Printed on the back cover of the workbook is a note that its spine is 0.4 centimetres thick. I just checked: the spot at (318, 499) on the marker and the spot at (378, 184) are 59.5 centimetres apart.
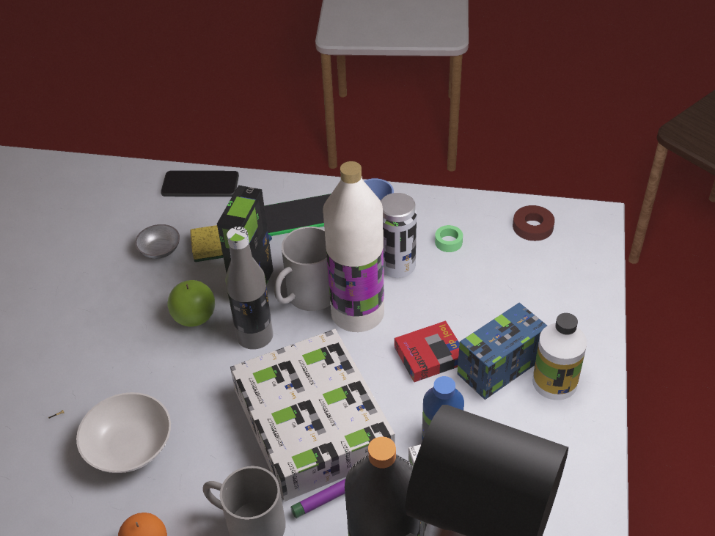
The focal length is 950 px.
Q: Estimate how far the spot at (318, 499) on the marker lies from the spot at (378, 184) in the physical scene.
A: 59.5 centimetres
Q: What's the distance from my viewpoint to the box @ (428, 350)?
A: 148.3 centimetres
